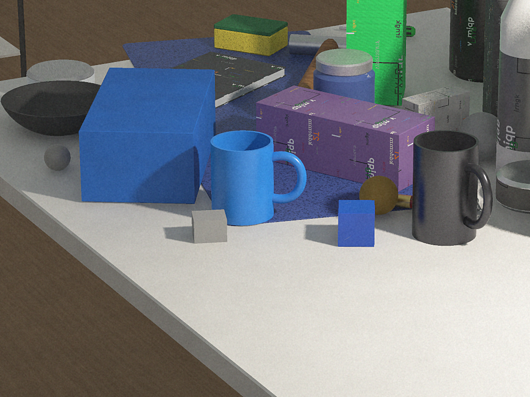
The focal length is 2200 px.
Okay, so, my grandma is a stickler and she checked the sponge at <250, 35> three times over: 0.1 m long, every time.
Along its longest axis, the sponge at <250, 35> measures 0.1 m.
